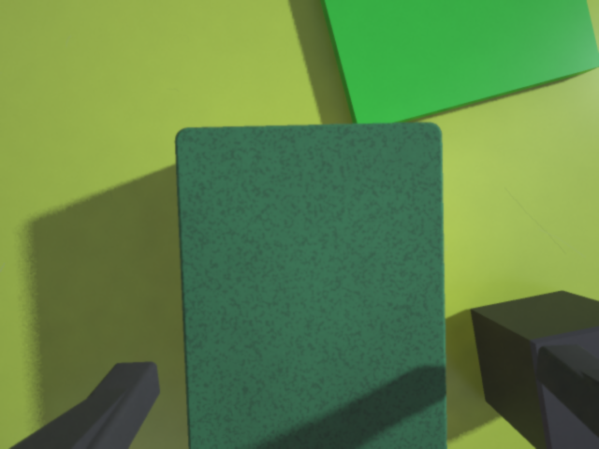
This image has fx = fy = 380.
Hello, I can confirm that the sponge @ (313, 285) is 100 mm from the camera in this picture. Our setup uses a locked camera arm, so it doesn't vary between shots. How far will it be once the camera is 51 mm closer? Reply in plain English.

It works out to 49 mm.

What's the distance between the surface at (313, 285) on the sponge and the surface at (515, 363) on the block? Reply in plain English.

I get 70 mm.

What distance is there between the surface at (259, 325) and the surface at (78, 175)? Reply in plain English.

87 mm

